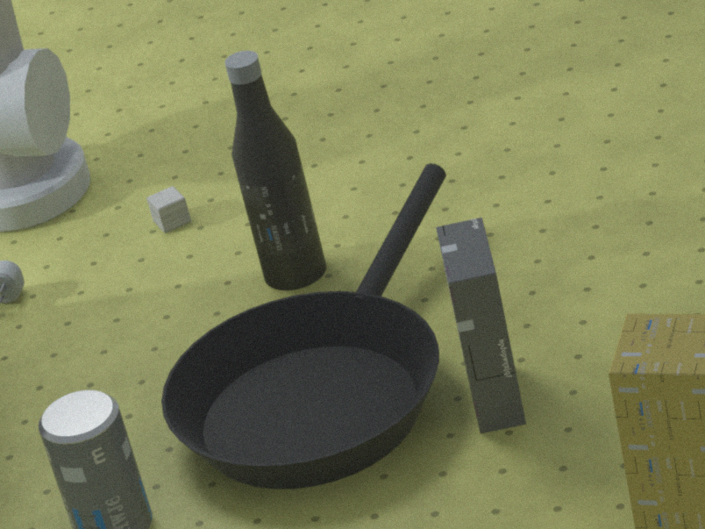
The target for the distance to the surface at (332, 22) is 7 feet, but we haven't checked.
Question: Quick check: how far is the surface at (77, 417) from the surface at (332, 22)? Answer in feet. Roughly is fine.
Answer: 3 feet

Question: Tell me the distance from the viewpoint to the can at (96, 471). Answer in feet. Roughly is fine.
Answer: 6 feet

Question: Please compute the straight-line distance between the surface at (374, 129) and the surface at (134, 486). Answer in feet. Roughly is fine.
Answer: 2 feet

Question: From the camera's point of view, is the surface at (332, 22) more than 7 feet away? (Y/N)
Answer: Y

